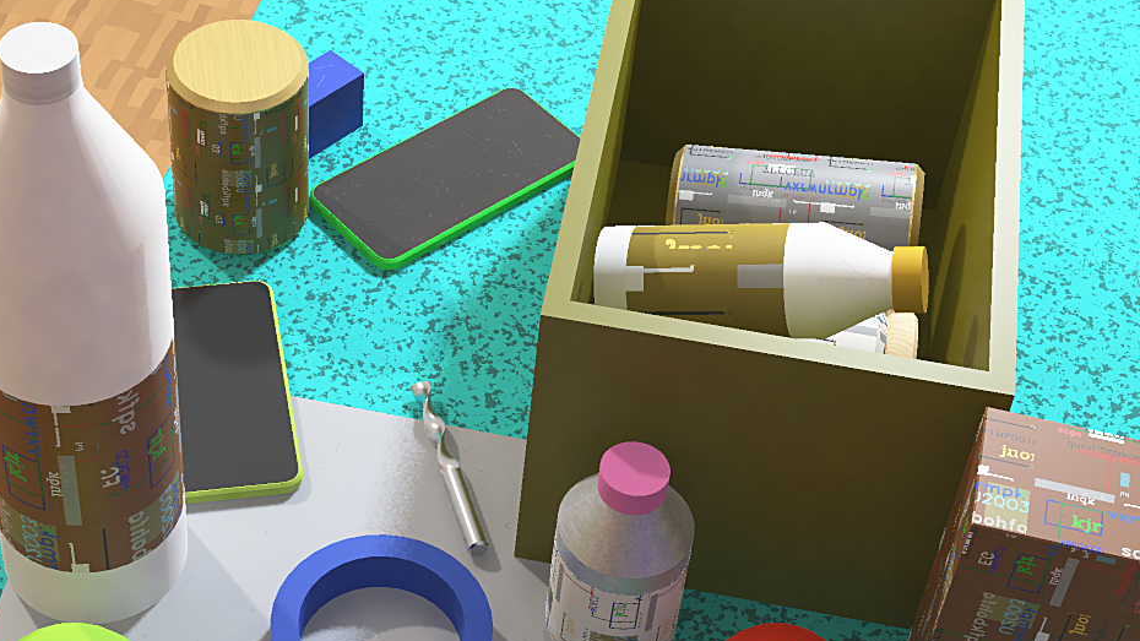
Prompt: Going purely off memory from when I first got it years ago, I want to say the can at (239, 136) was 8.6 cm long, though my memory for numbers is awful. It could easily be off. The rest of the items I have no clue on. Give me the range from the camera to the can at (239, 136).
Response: I'd estimate 114.1 cm.

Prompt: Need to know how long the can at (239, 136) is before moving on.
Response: About 12.6 cm, I think.

